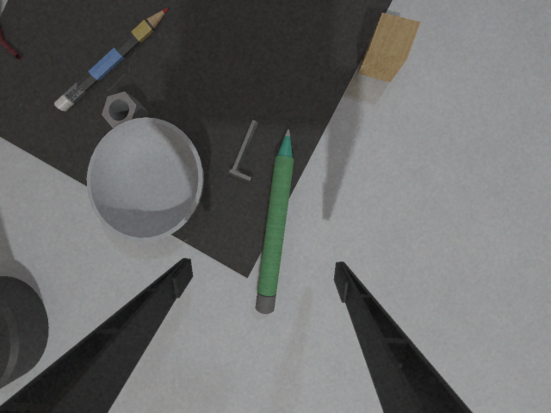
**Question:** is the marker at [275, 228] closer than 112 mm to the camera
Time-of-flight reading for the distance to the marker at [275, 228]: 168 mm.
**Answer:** no

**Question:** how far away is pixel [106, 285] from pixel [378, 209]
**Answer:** approximately 264 mm

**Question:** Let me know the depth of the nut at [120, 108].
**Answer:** approximately 196 mm

